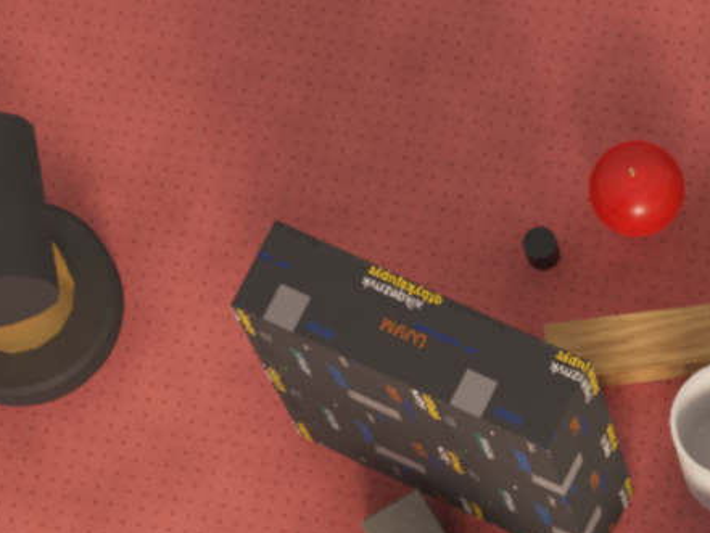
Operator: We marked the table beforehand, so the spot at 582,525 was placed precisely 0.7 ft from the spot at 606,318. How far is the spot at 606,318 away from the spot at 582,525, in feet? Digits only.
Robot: 0.7
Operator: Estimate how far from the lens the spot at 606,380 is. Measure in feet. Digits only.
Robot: 13.8
